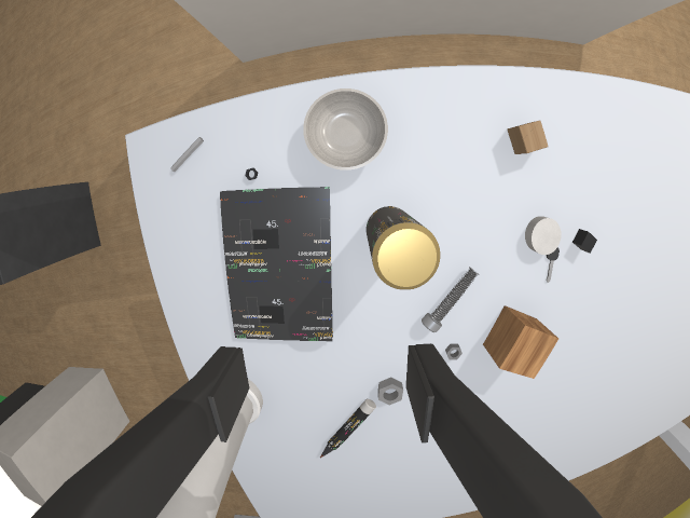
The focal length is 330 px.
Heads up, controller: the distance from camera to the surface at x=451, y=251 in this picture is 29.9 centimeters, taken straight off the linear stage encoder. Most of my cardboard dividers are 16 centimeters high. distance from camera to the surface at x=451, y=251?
29.9 centimeters

